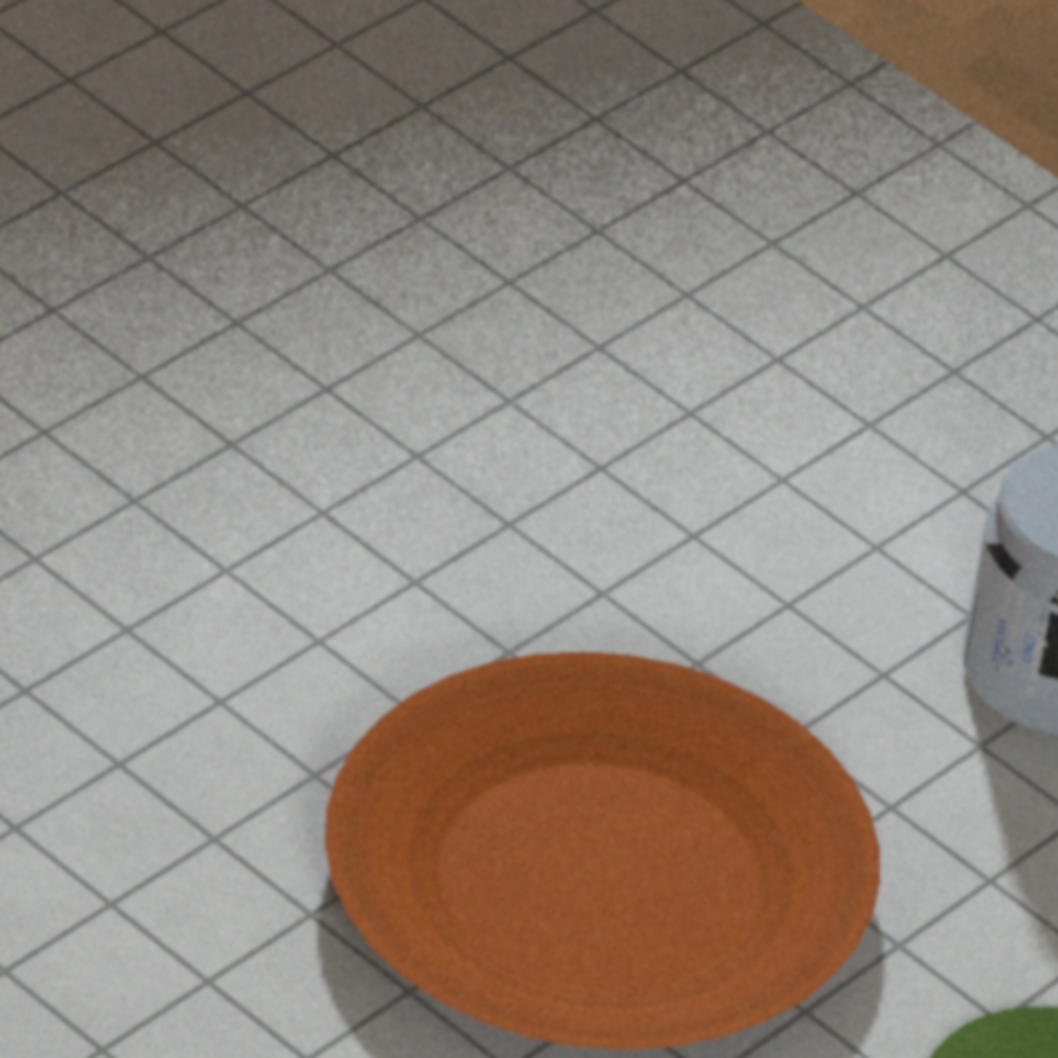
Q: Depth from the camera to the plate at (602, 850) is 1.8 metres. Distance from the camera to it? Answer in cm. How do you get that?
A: Depth ≈ 180.0 cm (as stated)
Answer: 180.0 cm
